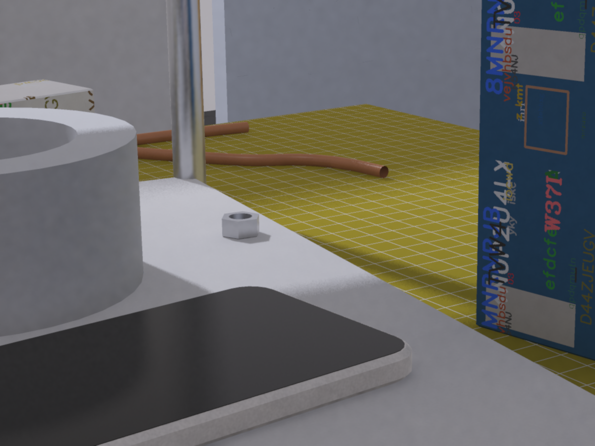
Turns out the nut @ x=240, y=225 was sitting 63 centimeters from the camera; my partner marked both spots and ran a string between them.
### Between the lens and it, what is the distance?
63 centimeters

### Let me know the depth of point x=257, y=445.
41 centimeters

